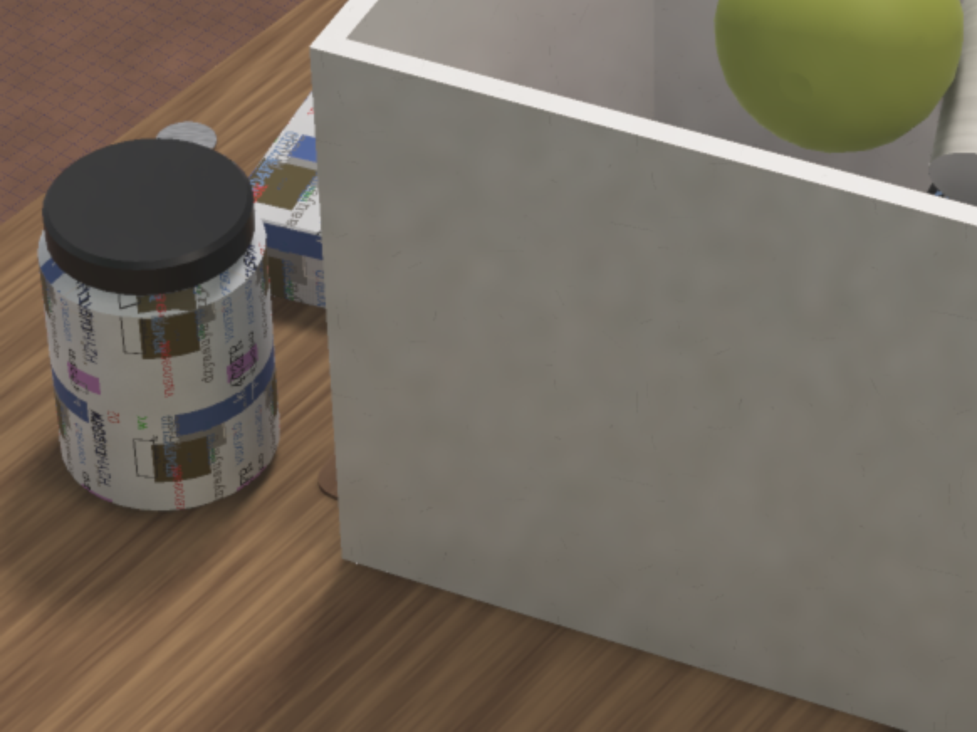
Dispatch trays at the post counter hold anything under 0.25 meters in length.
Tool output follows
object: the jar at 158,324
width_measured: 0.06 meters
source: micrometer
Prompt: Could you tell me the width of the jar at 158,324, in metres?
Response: 0.06 meters.

